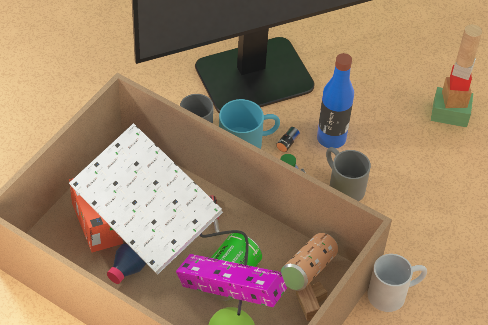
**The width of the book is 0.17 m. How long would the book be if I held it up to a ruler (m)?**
0.25 m

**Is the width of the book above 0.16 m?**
Yes

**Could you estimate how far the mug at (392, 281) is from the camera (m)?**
2.22 m

